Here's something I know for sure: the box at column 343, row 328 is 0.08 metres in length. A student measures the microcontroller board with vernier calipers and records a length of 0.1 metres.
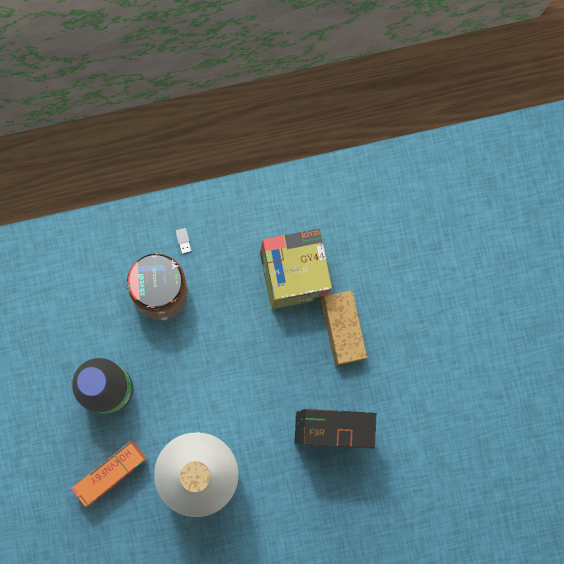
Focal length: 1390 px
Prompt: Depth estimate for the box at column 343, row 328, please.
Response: The camera is 1.58 metres from the box at column 343, row 328.

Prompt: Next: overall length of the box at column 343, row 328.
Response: 0.08 metres end to end.

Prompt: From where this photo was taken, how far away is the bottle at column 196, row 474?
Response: The depth is 1.32 metres.

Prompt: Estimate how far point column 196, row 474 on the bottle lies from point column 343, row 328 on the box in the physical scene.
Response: I get 0.34 metres.

